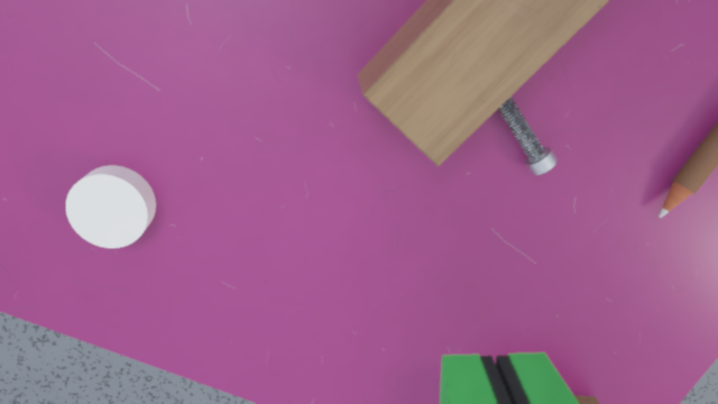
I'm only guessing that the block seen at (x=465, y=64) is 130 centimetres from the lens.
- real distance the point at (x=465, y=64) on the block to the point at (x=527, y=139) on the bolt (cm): 7
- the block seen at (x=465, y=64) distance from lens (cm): 19
